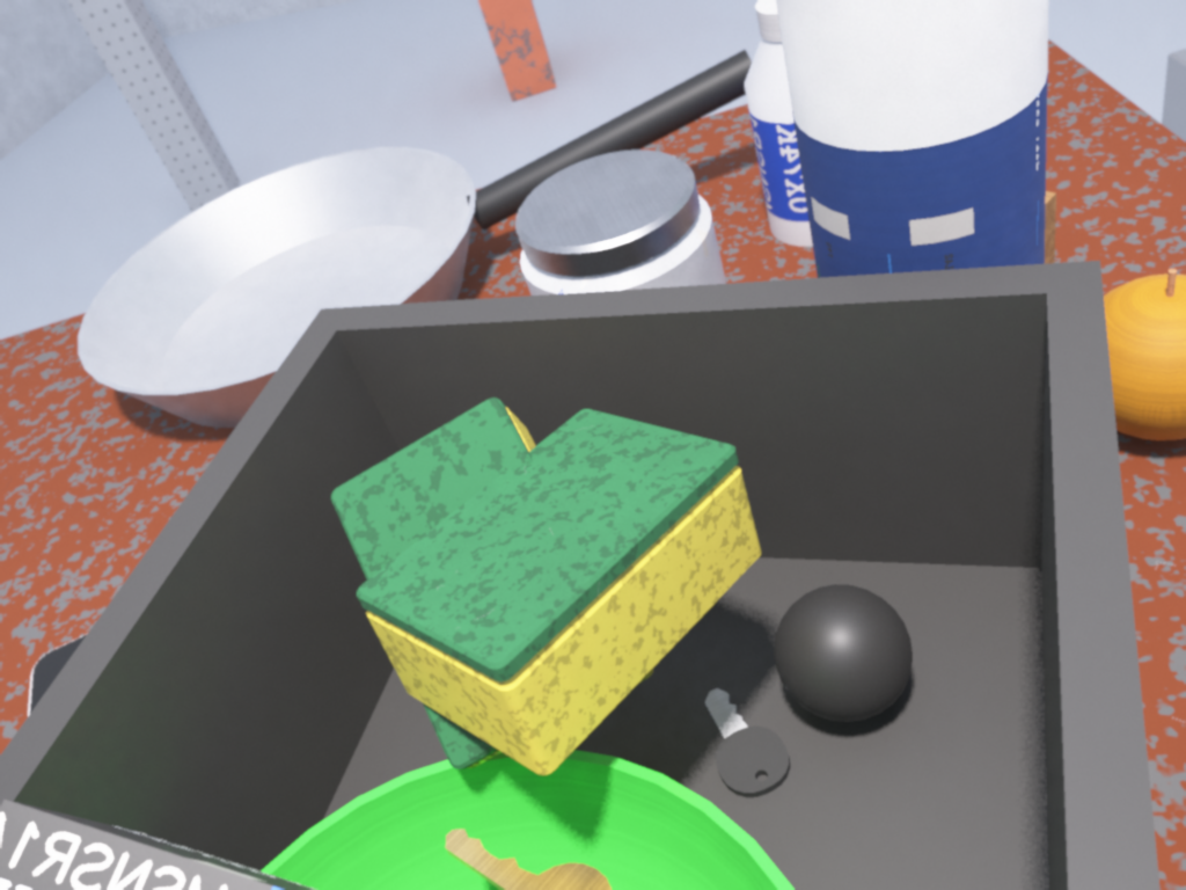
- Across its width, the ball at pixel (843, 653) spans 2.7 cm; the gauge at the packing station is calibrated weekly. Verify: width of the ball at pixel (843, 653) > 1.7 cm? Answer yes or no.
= yes
